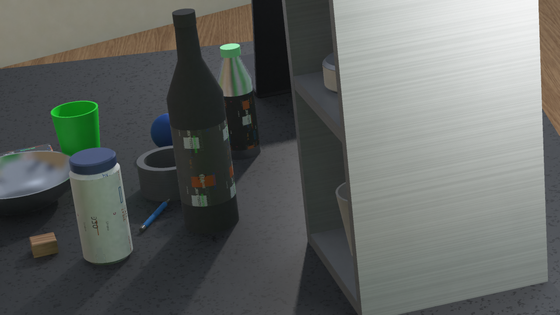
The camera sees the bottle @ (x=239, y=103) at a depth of 2.06 metres.
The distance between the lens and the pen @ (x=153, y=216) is 1.91 metres.
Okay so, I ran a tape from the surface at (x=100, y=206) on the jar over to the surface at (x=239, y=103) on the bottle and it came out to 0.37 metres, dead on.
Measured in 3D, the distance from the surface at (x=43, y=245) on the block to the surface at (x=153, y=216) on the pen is 0.16 metres.
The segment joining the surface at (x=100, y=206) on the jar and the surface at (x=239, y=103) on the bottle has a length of 0.37 metres.
